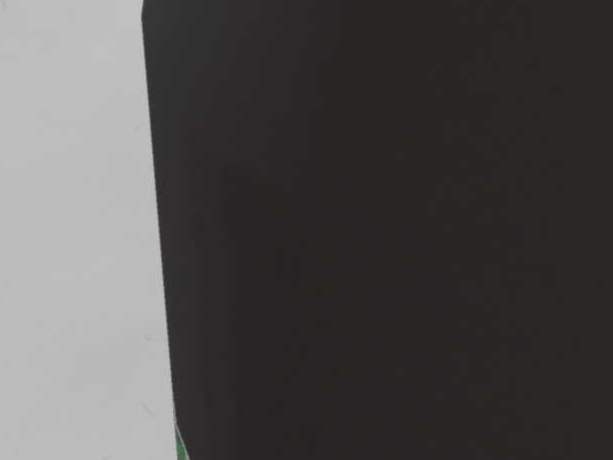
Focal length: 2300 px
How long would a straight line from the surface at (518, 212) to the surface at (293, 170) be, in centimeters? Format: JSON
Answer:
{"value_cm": 2.9}
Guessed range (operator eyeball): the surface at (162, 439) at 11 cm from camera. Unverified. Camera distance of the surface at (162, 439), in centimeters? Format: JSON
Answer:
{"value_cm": 56.5}
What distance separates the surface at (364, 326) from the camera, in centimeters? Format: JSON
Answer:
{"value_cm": 30.2}
